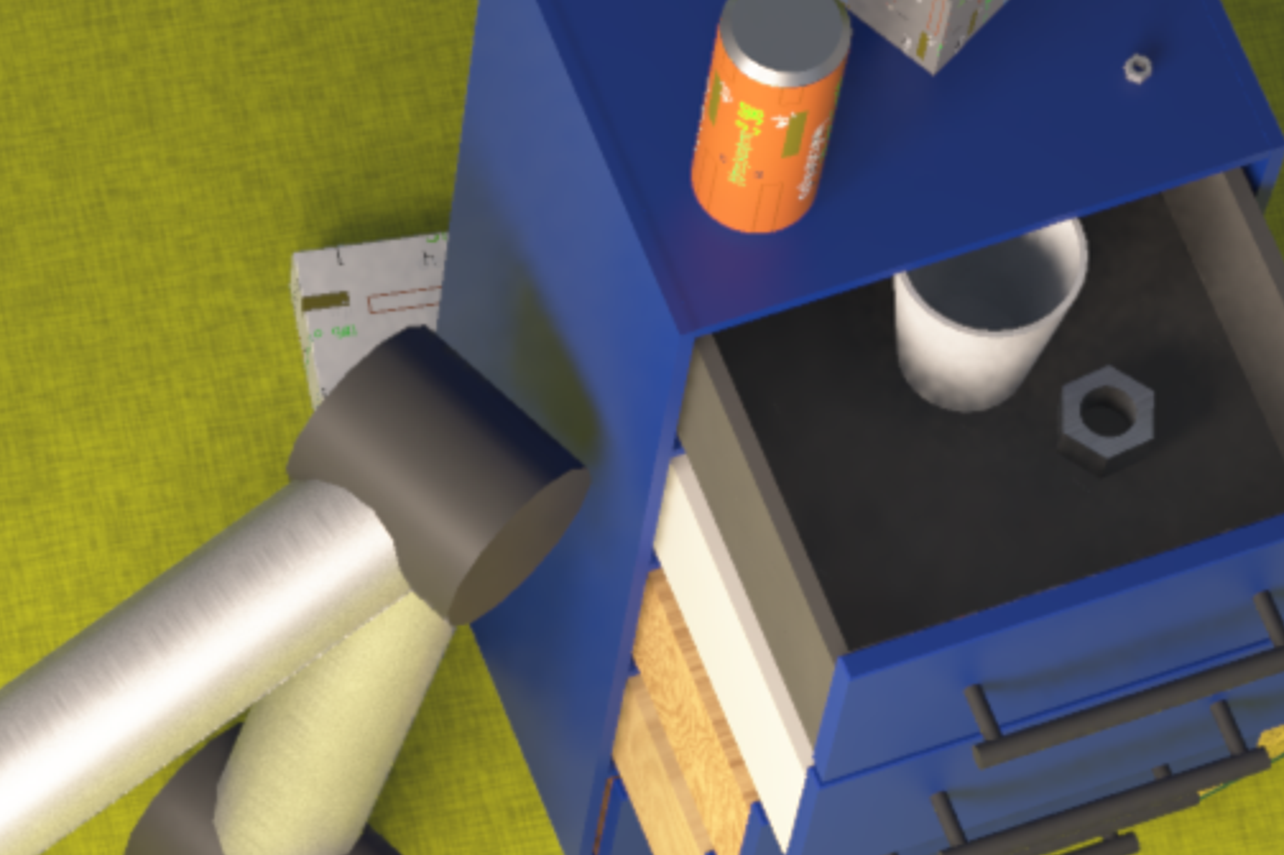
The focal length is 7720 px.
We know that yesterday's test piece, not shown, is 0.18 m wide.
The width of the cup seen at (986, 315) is 0.08 m.
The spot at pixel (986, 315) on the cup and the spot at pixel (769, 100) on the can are 0.25 m apart.
